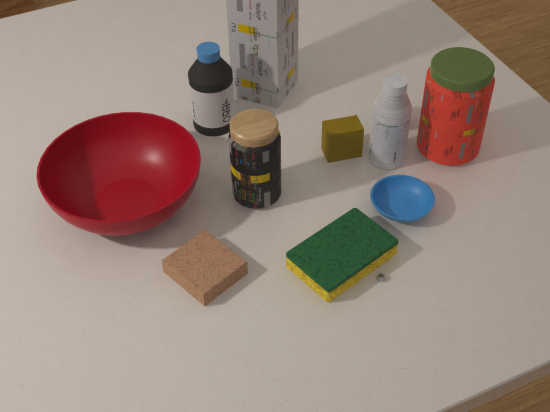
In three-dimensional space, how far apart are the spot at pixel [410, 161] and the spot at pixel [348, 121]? In the real scene, the spot at pixel [410, 161] and the spot at pixel [348, 121] are separated by 10 centimeters, point to point.
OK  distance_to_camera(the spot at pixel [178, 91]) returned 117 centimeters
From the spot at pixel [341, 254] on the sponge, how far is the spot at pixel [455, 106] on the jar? The segment joining the spot at pixel [341, 254] on the sponge and the spot at pixel [455, 106] on the jar has a length of 23.5 centimeters.
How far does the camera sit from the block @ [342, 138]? In camera coordinates, the block @ [342, 138] has a depth of 103.4 centimeters.
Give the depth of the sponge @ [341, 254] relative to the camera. The camera sees the sponge @ [341, 254] at a depth of 91.4 centimeters.
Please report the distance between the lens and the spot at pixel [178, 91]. The spot at pixel [178, 91] has a depth from the camera of 117 centimeters.
